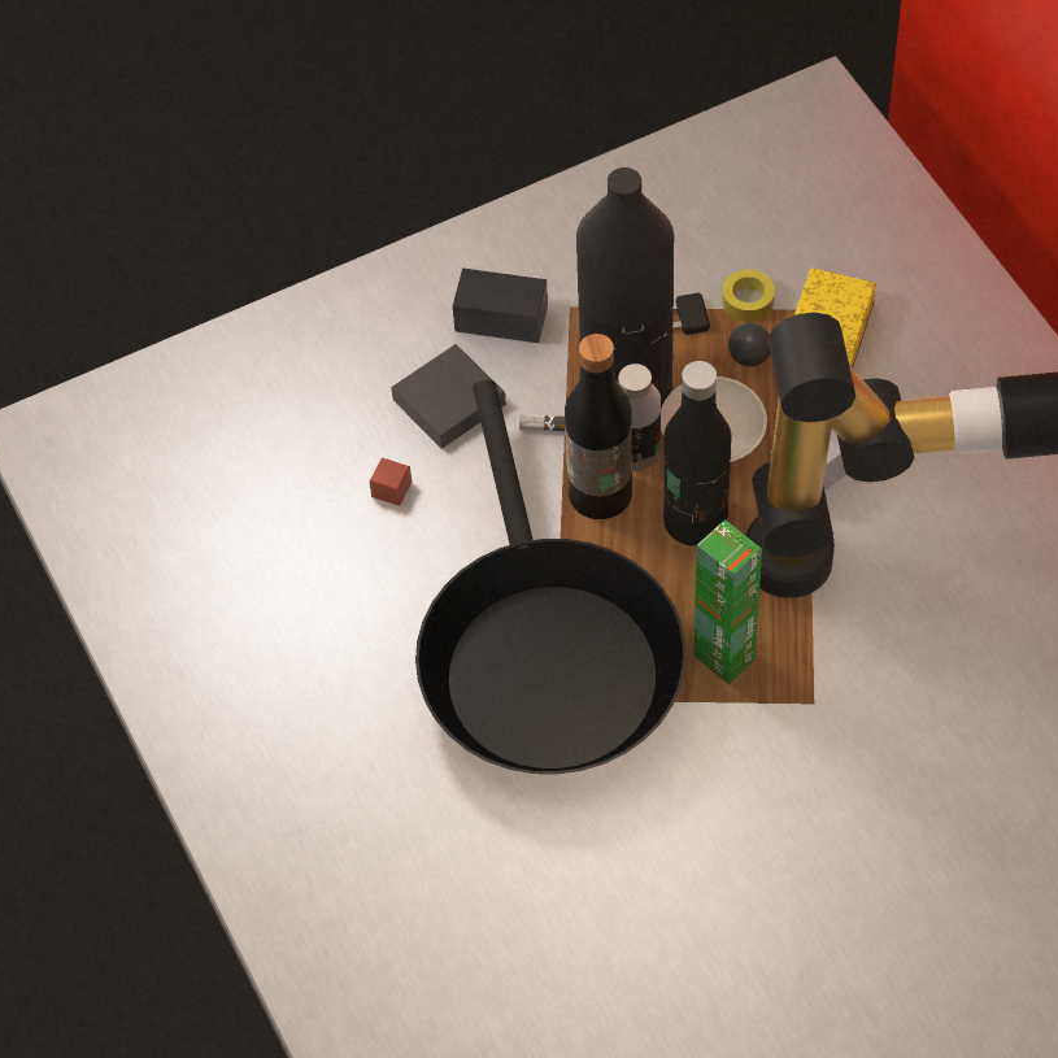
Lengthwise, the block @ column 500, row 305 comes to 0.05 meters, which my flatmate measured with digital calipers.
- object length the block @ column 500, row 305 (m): 0.05
